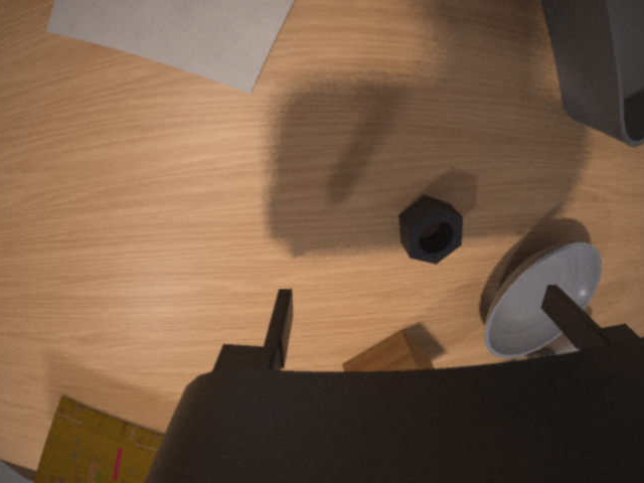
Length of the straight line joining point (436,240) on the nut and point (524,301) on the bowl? Around 9.4 cm.
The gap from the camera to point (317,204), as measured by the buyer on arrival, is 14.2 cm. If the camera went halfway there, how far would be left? 7.1 cm.
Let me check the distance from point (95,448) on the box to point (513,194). Around 32.7 cm.
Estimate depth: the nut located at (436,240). Around 15.3 cm.
